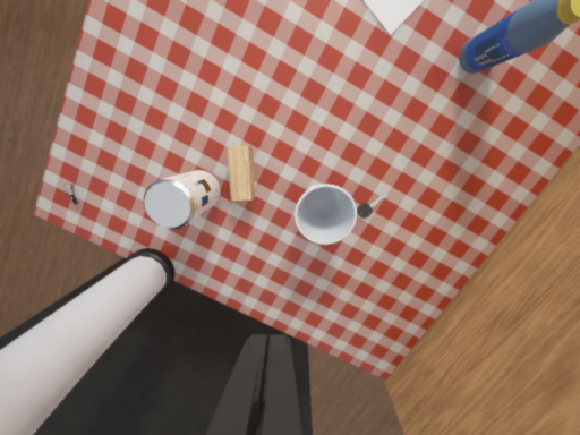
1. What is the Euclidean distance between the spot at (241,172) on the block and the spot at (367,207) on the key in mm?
That's roughly 218 mm.
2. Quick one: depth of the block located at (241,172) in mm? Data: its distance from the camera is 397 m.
397 m can't be right. It looks like about 397 mm.
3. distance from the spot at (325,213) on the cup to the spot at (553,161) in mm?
Roughly 373 mm.
